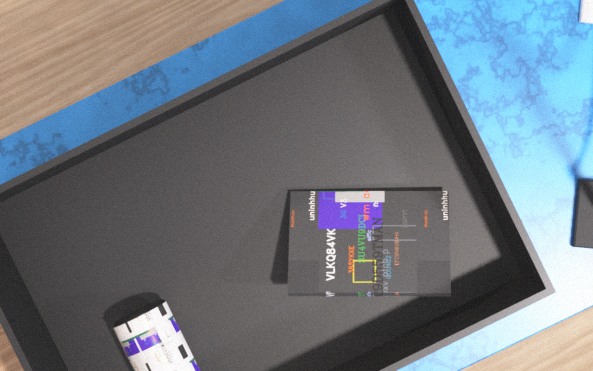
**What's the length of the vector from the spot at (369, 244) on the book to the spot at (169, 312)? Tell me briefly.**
Estimated: 27 centimeters.

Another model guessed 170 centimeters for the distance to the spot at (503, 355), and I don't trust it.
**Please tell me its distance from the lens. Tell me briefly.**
246 centimeters, roughly.

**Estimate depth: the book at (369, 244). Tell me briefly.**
Roughly 170 centimeters from the viewpoint.

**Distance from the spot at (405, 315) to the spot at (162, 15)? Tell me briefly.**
The distance is about 92 centimeters.

